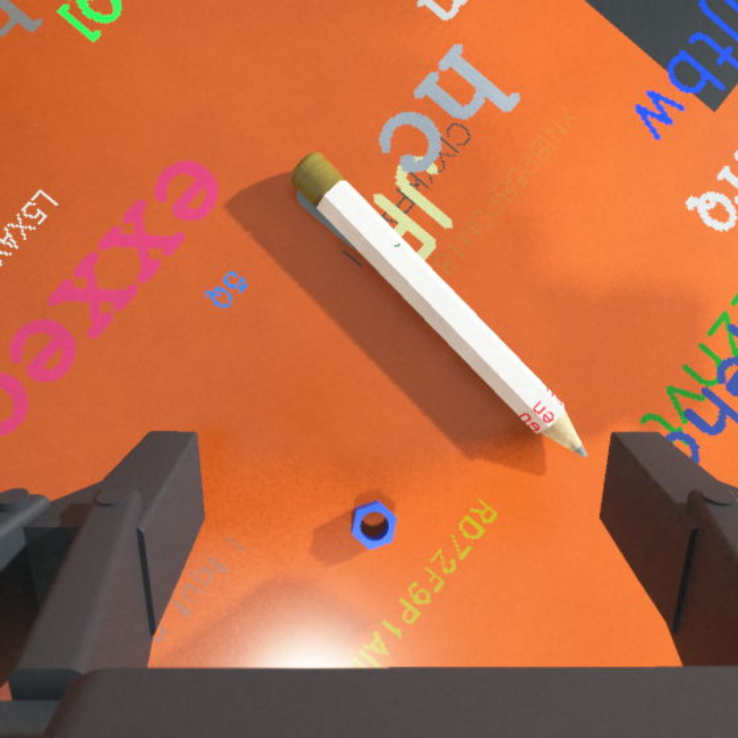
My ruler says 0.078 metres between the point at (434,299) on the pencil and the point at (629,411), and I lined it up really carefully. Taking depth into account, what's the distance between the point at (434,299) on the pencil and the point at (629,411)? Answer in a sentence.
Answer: The direct distance between the point at (434,299) on the pencil and the point at (629,411) works out to 0.078 metres.
